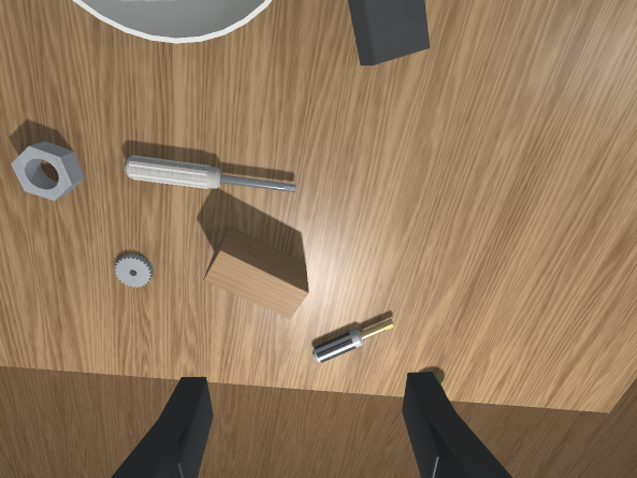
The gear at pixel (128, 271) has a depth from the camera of 13 inches.
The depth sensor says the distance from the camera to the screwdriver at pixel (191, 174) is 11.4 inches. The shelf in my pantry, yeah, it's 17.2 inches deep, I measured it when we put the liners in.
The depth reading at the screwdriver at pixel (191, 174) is 11.4 inches.
